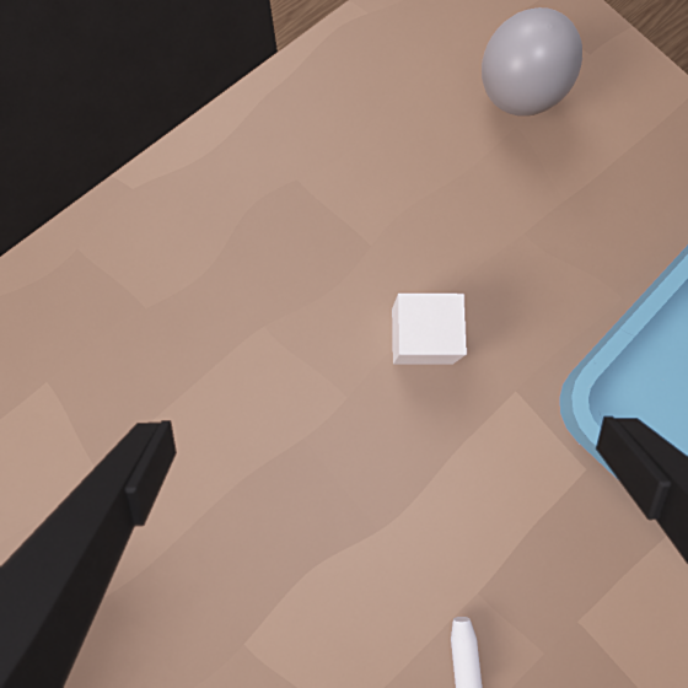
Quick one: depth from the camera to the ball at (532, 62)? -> 21.6 cm
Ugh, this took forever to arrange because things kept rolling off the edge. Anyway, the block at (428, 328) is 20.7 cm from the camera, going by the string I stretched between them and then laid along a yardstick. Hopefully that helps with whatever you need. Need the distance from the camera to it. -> 20.7 cm
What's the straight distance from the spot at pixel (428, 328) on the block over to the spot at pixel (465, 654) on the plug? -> 12.5 cm
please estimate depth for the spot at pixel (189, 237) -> 23.9 cm
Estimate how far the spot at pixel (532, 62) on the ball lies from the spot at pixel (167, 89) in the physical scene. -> 47.5 cm
